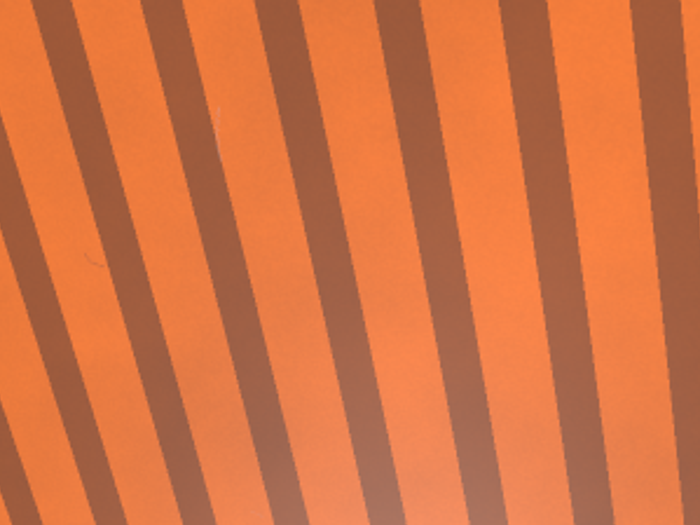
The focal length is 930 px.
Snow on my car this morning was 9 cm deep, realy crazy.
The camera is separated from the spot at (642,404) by 20 cm.
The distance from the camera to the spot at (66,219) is 19 cm.
